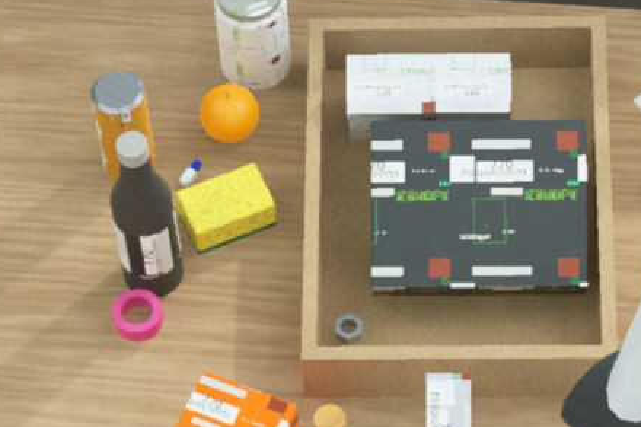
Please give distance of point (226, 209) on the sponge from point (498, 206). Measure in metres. 0.28 m
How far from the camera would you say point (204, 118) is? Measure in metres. 3.17 m
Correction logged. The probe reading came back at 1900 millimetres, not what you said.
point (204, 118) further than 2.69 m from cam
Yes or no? no
